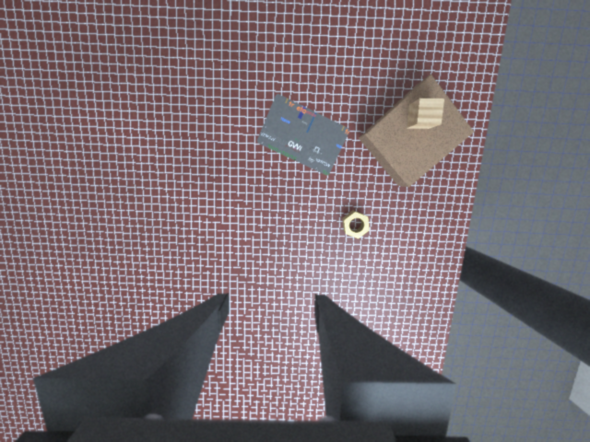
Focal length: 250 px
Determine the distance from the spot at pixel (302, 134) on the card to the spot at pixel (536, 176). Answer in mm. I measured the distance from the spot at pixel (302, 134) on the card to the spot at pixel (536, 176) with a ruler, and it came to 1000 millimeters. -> 1000
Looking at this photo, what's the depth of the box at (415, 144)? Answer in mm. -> 190
